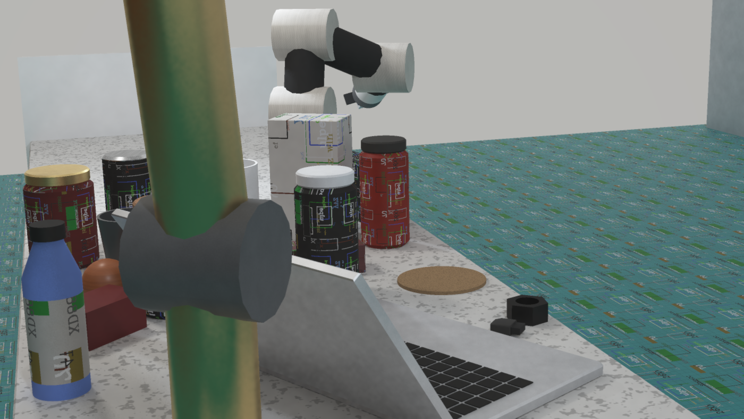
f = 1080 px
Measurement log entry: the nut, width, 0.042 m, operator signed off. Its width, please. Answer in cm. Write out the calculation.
Physical size = 4.2 cm, as given
So the width is 4.2 cm.
